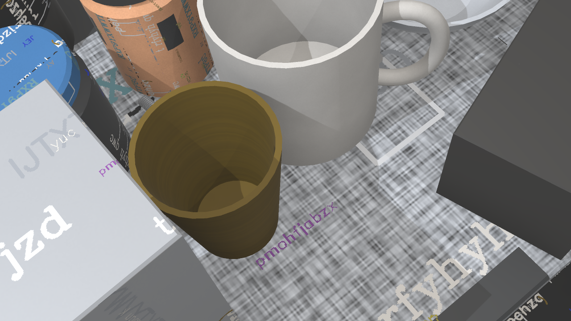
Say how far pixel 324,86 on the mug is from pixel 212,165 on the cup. ~3.4 inches
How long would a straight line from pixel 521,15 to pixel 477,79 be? Estimated: 2.3 inches.
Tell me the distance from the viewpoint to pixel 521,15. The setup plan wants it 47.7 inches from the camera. Pixel 521,15 sits about 16.4 inches away.
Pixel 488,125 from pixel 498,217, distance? Close to 2.6 inches.
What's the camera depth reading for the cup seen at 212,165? That's 14.2 inches.
